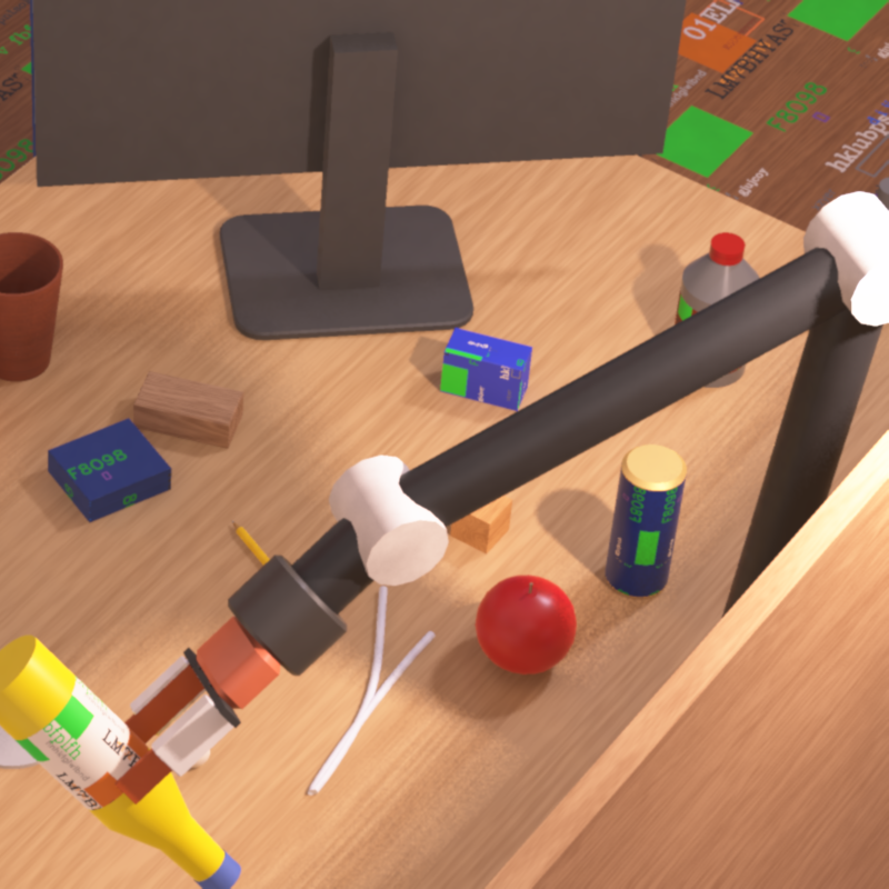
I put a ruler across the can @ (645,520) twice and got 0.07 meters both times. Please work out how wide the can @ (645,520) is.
0.07 meters
